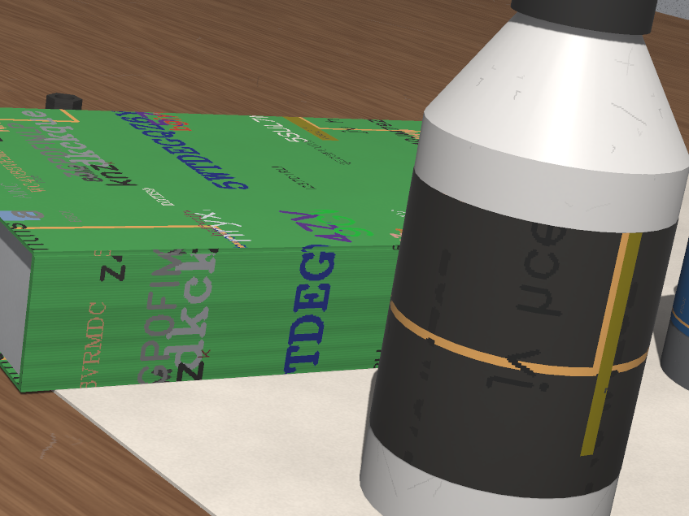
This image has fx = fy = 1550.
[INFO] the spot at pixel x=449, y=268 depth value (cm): 32
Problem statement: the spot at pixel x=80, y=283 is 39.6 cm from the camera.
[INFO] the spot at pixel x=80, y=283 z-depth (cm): 39.6
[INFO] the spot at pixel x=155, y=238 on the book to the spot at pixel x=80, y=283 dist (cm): 2.7
